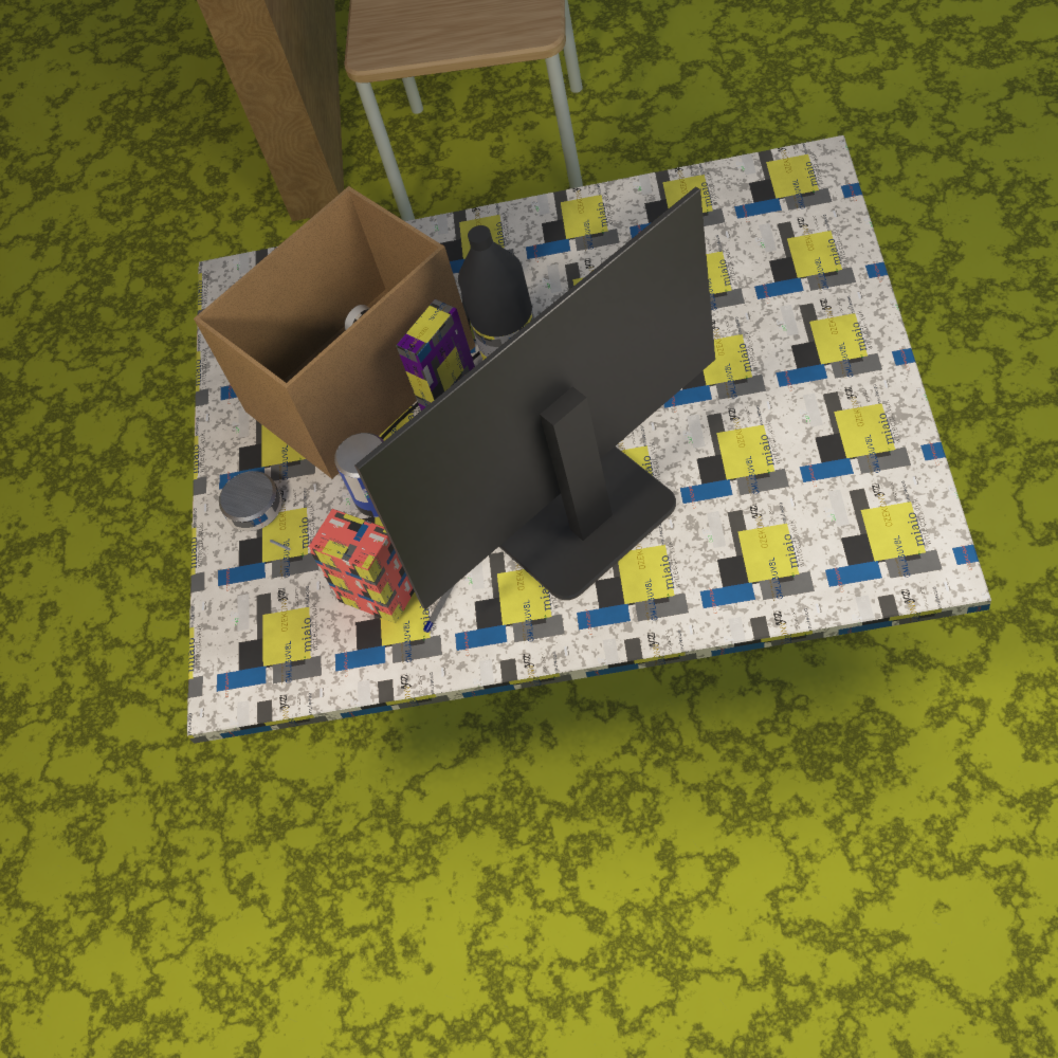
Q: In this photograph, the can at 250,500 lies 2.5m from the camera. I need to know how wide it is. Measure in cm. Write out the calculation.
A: Distance from the camera ≈ 250.0 cm (given)
Edge pixels: (224, 516), (275, 486)
Size in pixels = sqrt((275 - 224)^2 + (516 - 486)^2) = 59 px
Focal length ≈ 1450 px
Real size = distance from the camera * size in pixels / focal length = 250.0 * 59 / 1450 = 10.2 cm
